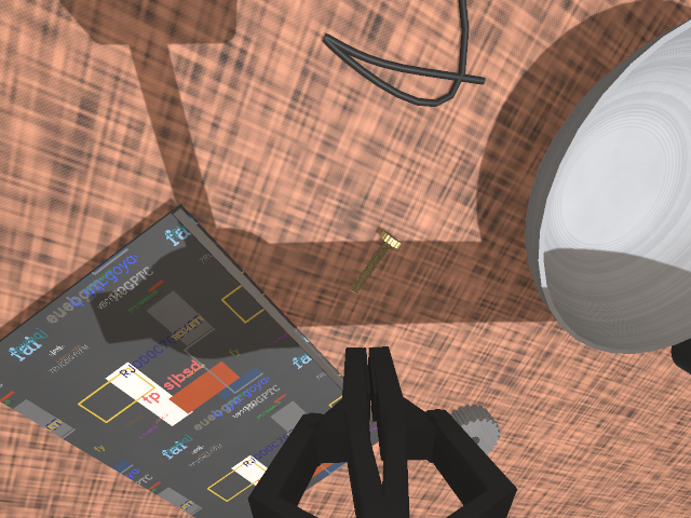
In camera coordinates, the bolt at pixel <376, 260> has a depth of 22.6 cm.
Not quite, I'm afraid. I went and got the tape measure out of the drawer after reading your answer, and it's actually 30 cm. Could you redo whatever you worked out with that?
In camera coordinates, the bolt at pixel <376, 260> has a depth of 30 cm.
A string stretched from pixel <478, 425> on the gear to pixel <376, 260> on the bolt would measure 23.2 cm.
